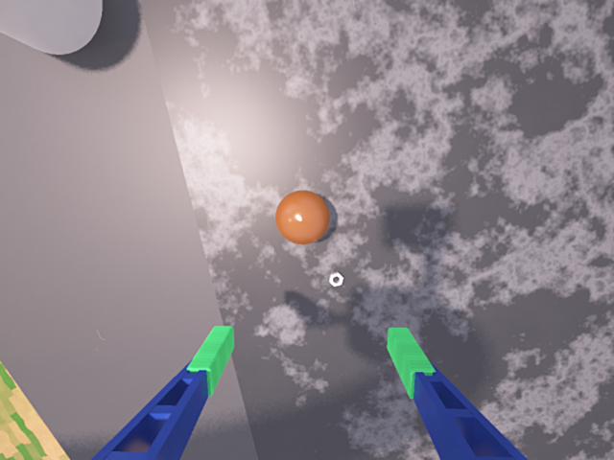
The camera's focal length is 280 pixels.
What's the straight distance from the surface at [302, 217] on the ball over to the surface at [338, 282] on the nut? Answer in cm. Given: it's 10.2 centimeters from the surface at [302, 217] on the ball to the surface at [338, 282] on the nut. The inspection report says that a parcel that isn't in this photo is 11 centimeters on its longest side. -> 10.2 centimetres
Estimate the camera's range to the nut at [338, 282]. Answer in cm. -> 31.3 centimetres
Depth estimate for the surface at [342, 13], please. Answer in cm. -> 27 centimetres
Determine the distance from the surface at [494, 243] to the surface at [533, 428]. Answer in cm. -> 24.9 centimetres
